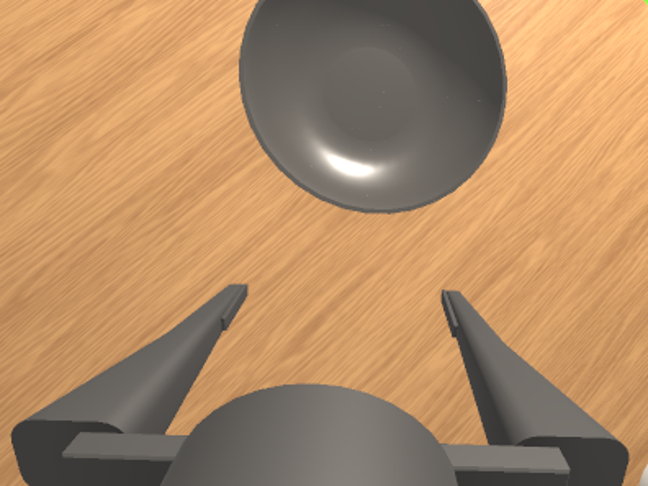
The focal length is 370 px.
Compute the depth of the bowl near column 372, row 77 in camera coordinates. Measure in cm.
26.4
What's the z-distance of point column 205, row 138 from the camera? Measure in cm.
26.8
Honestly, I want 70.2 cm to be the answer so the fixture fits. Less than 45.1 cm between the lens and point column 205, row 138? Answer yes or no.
yes
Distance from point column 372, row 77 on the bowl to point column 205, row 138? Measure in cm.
13.1
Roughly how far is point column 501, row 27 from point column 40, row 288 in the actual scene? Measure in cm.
39.1
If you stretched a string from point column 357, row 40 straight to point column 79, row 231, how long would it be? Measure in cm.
23.7
